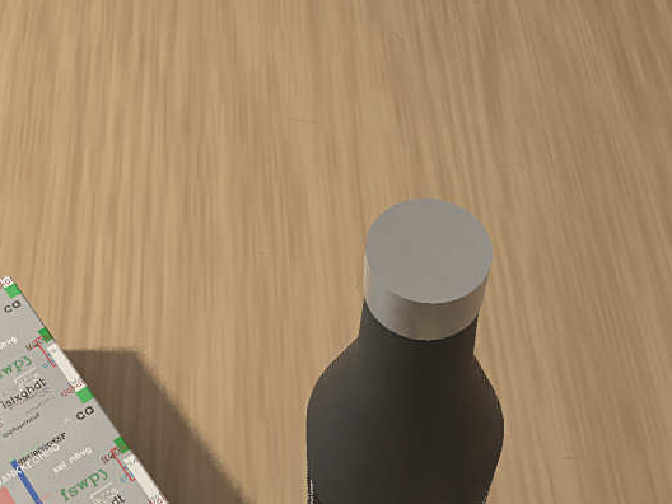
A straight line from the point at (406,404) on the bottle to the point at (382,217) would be 5.6 cm long.
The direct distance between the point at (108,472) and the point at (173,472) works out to 7.1 cm.
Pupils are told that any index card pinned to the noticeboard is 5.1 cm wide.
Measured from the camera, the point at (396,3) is 64.2 cm away.
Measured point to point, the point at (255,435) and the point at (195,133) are 17.4 cm apart.
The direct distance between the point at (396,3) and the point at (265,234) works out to 17.4 cm.
